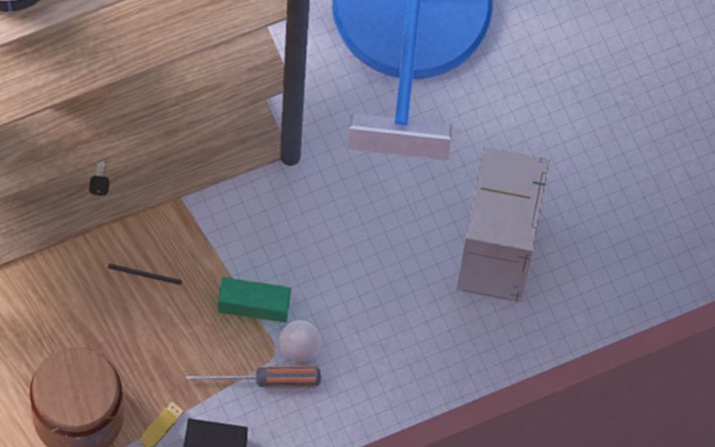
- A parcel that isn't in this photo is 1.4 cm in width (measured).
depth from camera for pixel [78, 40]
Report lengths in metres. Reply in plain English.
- It's 3.66 m away.
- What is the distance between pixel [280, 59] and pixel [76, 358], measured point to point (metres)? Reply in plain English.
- Roughly 0.34 m in a straight line.
